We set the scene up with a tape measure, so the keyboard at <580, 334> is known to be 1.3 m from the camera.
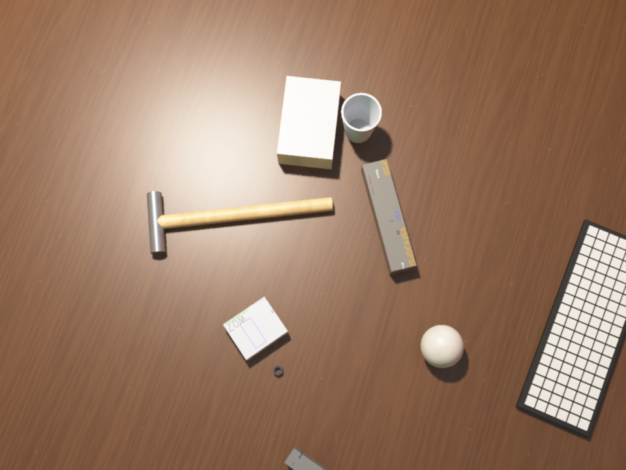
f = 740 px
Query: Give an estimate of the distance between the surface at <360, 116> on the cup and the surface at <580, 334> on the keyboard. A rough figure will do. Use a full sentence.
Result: The vector from the surface at <360, 116> on the cup to the surface at <580, 334> on the keyboard has a length of 0.6 m.
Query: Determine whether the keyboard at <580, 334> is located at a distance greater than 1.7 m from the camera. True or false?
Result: False
